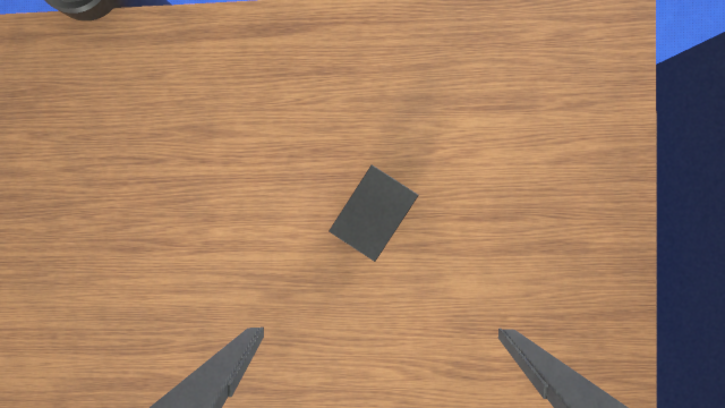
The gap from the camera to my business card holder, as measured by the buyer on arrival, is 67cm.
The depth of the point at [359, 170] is 37.4cm.
